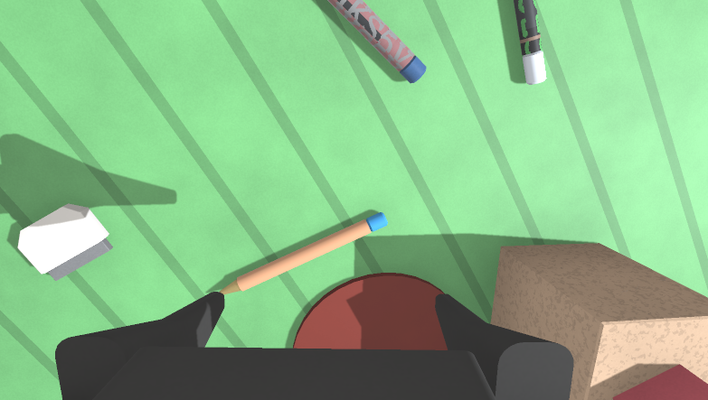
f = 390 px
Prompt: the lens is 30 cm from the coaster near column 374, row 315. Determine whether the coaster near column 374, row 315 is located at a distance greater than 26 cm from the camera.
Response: yes

